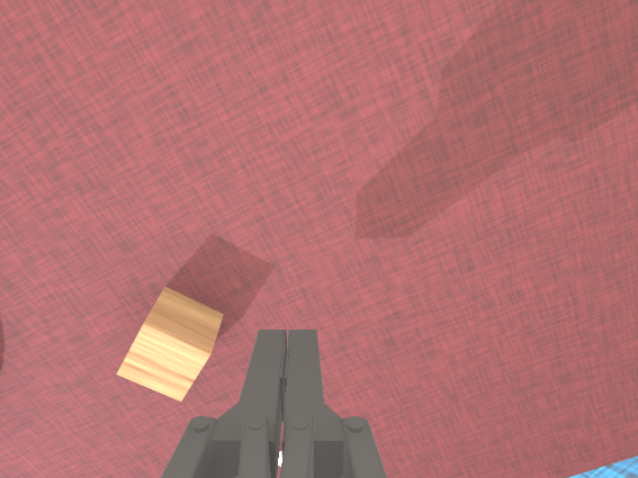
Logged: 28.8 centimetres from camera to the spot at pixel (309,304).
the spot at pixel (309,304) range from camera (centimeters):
28.8
